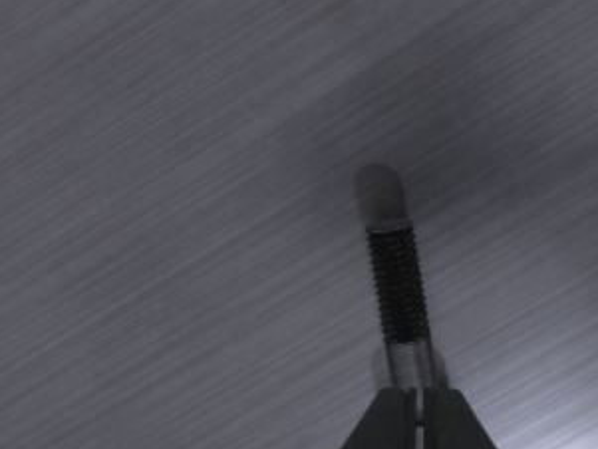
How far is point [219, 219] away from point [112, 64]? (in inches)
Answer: ~1.8in.
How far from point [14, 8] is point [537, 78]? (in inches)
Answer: ~4.9in.
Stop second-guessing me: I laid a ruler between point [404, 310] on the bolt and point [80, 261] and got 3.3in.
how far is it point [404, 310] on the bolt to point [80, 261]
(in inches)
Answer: 3.3in.
